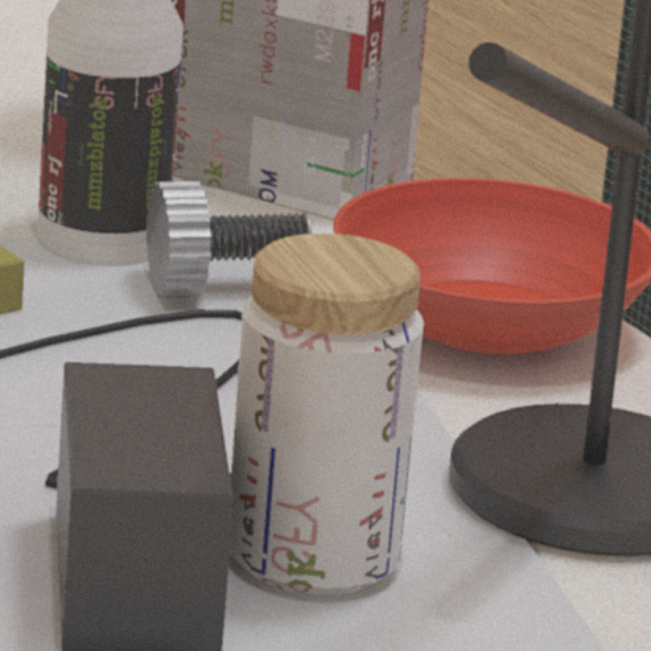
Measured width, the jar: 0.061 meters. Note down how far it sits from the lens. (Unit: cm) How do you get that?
Physical span ≈ 6.1 cm (from the question)
Edges: (235, 406), (413, 422)
Span in pixels = √((413 - 235)² + (422 - 406)²) = 179 px
Focal length ≈ 3510 px
Depth = focal length × physical span / span in pixels = 3510 × 6.1 / 179 = 119.6 cm
